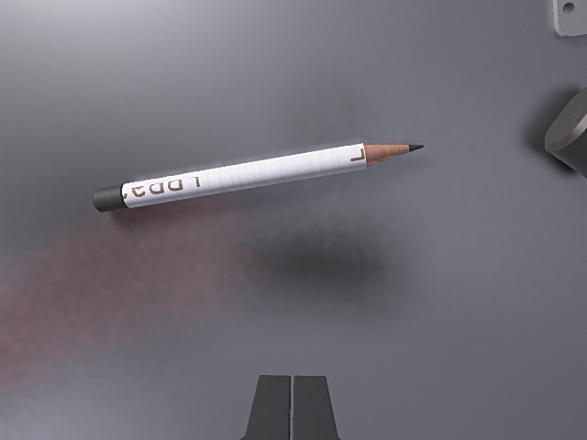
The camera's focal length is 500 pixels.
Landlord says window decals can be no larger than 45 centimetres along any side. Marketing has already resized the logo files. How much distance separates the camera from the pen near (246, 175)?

18.3 centimetres

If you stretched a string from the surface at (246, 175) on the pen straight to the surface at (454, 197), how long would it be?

7.9 centimetres

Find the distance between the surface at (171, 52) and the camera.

18.6 centimetres

